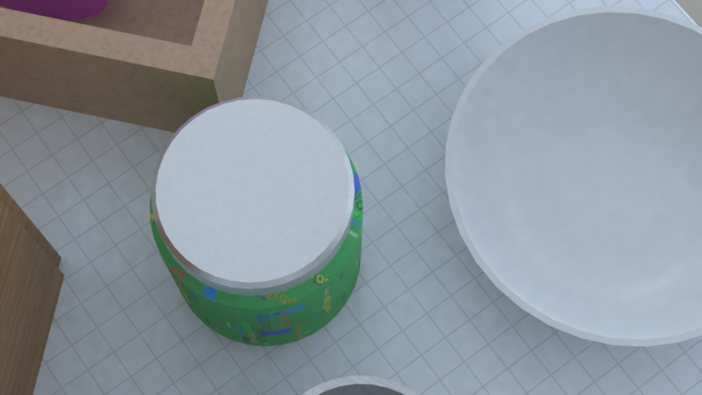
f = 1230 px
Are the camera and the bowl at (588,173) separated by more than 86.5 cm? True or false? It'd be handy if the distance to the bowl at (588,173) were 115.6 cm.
False

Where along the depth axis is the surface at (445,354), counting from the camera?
54.8 cm or so.

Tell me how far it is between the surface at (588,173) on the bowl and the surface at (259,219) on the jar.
Somewhere around 18 cm.

